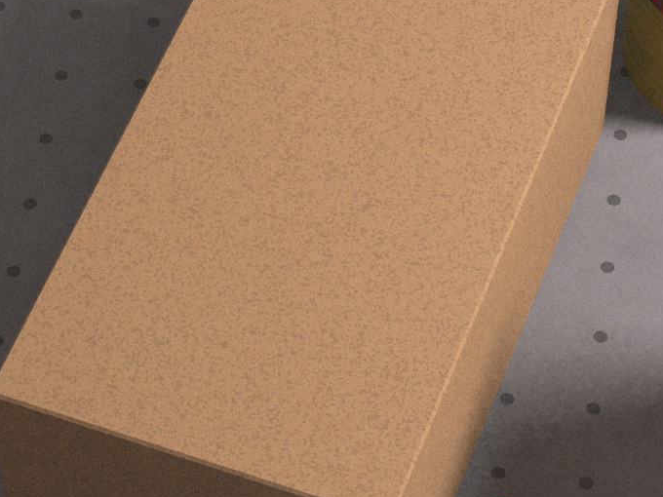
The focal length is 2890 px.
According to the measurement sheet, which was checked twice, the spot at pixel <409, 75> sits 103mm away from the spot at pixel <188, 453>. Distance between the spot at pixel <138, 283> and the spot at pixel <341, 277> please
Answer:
41mm
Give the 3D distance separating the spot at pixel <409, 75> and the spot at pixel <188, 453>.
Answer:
103mm
